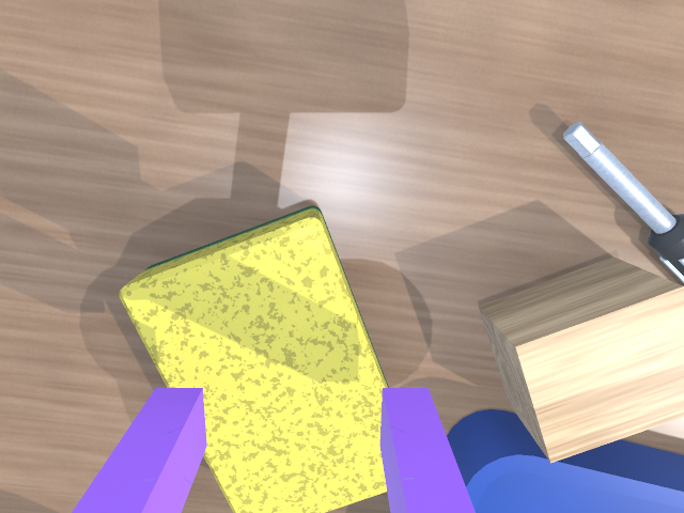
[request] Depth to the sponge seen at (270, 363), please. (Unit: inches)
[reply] Roughly 6 in
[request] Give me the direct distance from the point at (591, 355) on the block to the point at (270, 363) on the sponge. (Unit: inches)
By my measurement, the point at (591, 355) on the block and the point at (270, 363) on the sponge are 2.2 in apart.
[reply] 2.2 in
